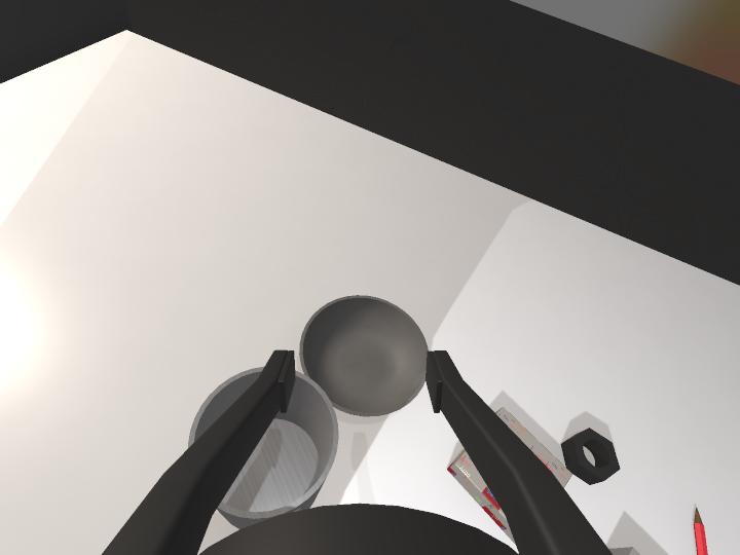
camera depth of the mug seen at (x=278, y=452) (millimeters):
321
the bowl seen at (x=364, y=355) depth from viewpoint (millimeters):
385
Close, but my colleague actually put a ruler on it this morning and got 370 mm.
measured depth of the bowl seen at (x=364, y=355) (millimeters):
370
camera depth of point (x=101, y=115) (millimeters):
502
